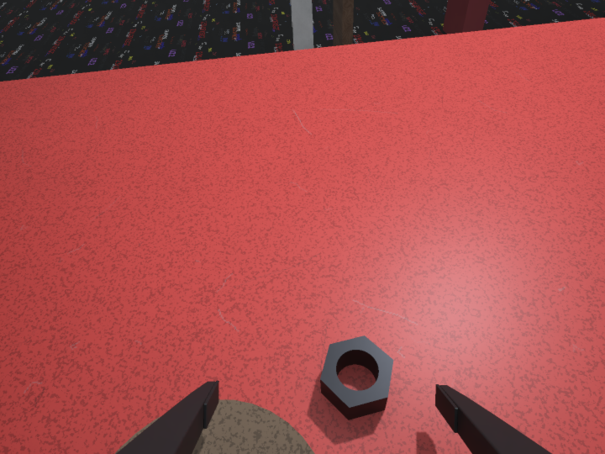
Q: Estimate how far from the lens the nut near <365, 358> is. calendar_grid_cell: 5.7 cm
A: 16.6 cm.
